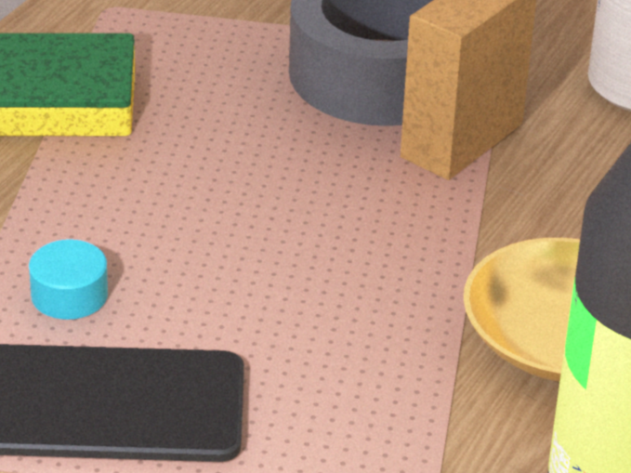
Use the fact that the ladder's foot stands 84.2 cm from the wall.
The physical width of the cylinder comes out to 4 cm.
